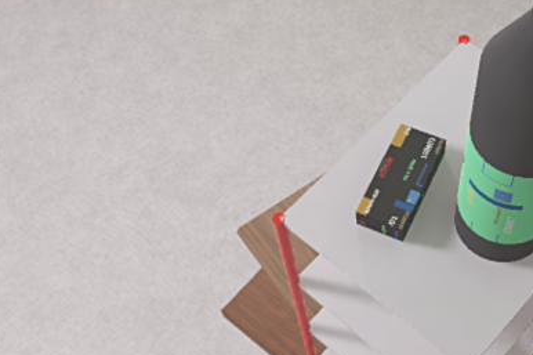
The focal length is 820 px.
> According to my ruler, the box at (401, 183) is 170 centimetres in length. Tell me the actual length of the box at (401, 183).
Roughly 11.1 centimetres. The 170 centimetres figure must have the wrong number or unit.
